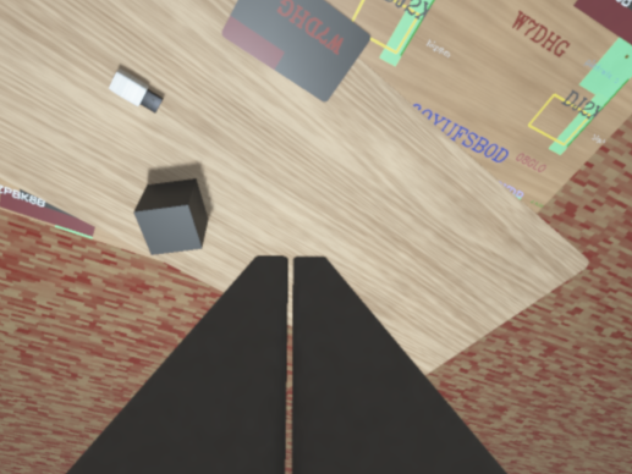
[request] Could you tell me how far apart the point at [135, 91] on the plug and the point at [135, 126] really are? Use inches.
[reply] 1.2 inches
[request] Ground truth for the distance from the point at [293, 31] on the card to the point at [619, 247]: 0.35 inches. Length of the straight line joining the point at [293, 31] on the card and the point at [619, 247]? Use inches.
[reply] 0.35 inches can't be right. It looks like about 69.7 inches.
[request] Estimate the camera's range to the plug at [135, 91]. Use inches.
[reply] 11.3 inches
